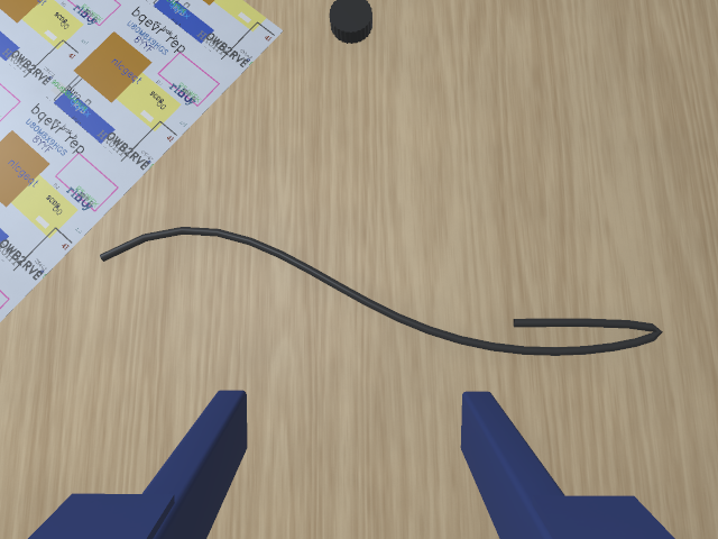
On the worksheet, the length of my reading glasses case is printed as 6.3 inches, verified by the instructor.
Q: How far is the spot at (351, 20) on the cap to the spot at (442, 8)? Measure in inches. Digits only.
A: 2.7
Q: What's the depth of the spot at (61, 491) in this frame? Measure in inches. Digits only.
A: 13.8
